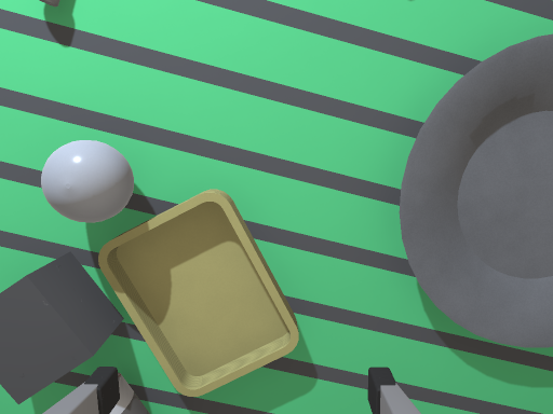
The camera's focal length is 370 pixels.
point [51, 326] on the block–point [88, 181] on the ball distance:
0.071 meters
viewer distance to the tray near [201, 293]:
0.207 meters
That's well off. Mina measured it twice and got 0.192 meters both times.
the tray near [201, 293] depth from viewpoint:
0.192 meters
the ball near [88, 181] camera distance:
0.149 meters
